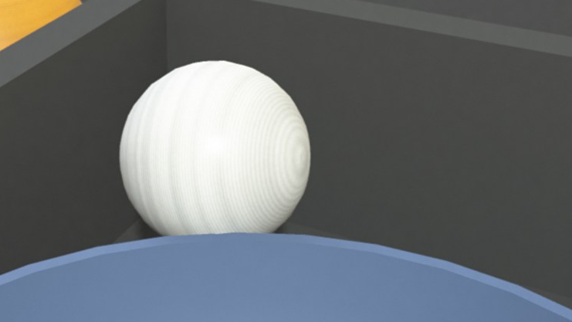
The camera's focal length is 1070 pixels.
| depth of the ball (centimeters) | 21.9 |
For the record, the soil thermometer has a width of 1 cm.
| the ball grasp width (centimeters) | 4.1 |
